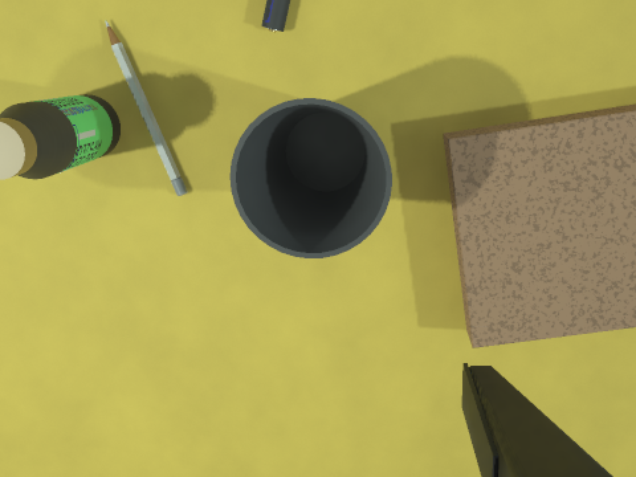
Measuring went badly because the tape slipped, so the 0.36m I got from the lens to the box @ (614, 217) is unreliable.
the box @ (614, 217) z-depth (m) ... 0.419
